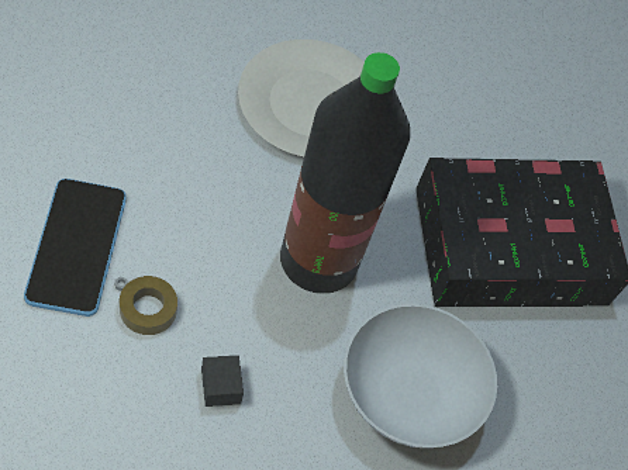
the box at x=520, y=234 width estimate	0.212 m.
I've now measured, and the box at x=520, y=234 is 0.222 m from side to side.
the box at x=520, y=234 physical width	0.222 m.
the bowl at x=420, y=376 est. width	0.164 m.
